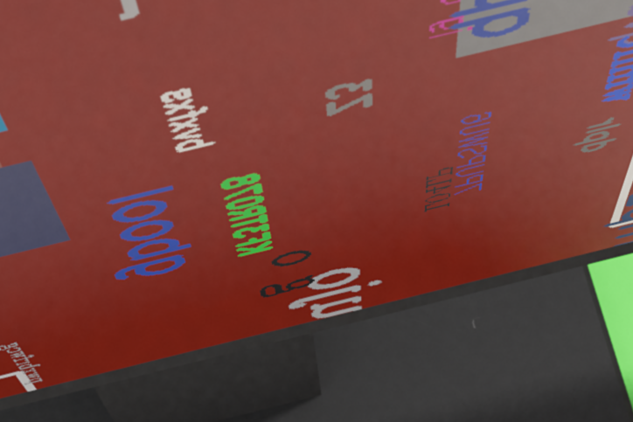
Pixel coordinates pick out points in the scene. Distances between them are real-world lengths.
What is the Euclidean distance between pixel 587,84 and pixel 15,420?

Roughly 0.25 m.

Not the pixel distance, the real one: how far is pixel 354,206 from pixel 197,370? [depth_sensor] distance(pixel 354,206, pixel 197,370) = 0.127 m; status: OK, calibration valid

It comes to 0.127 m.

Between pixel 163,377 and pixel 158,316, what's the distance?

I get 0.083 m.

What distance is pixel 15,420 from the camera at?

Depth: 0.525 m.

